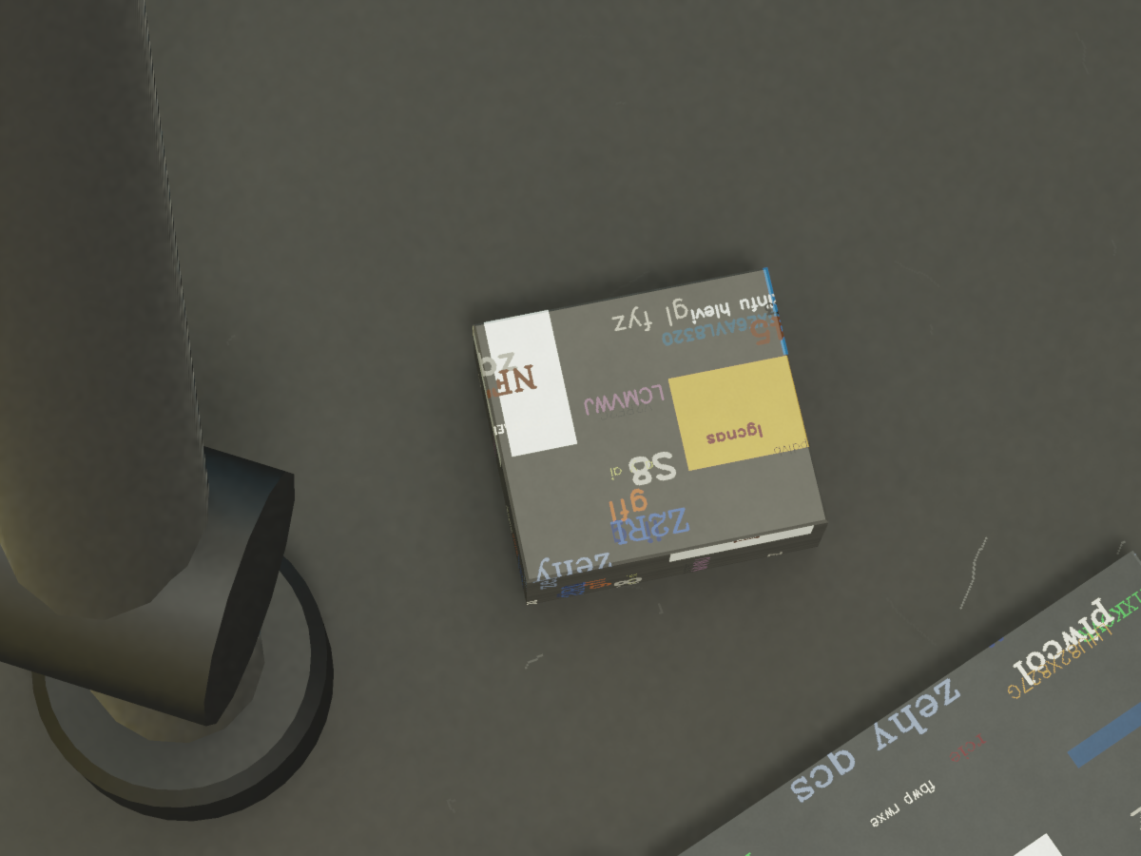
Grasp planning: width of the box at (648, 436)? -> 8.4 centimeters.
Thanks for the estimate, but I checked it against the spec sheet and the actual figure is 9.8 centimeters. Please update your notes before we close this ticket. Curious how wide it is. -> 9.8 centimeters.
